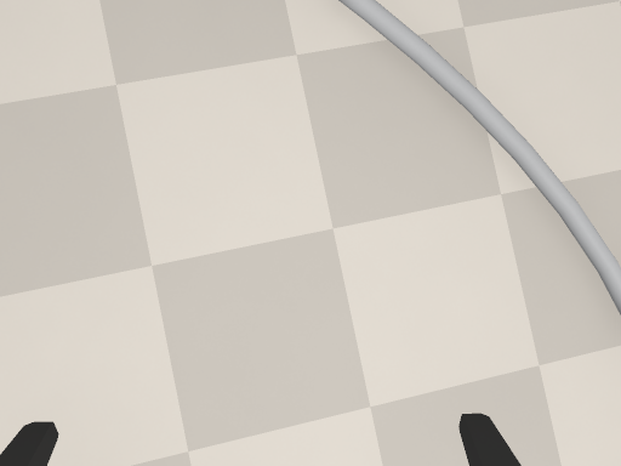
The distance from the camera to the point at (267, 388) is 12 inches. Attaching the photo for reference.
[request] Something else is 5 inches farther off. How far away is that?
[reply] That comes to 17 inches.
